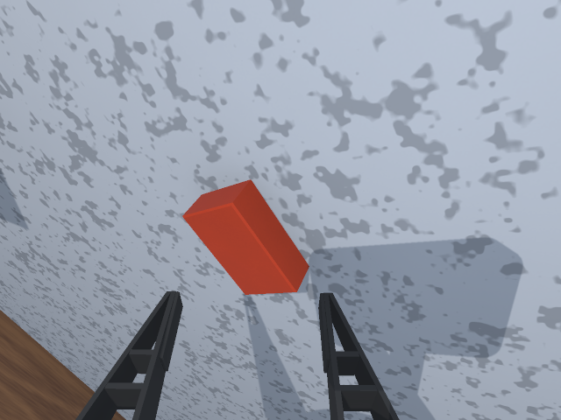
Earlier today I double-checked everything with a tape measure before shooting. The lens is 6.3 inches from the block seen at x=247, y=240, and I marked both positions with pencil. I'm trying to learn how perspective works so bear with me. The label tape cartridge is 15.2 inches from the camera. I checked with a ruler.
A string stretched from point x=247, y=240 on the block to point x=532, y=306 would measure 4.4 inches.
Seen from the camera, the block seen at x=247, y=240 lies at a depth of 6.3 inches.
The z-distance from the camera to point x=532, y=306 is 5.7 inches.
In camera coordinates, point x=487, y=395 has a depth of 7.5 inches.
